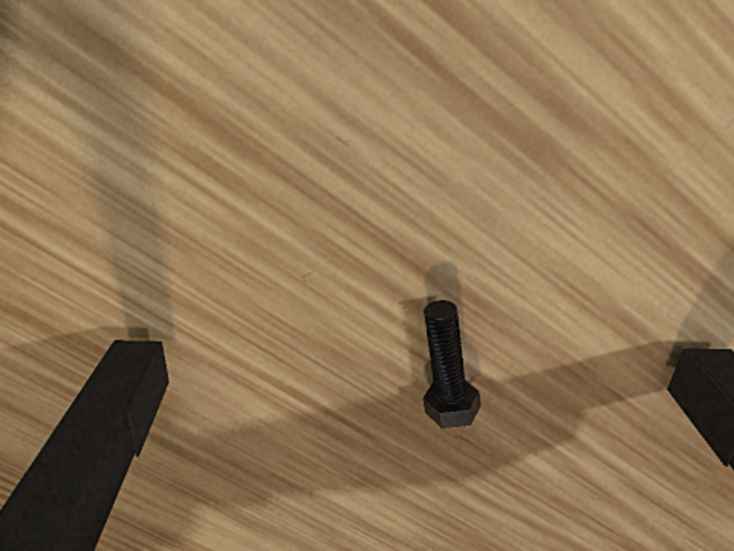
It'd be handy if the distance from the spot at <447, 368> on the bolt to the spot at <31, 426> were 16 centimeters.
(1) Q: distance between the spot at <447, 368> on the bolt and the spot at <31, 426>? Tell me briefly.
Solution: Estimated: 9.1 centimeters.
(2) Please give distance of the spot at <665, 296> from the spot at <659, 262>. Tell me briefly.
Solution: Roughly 0.7 centimeters.
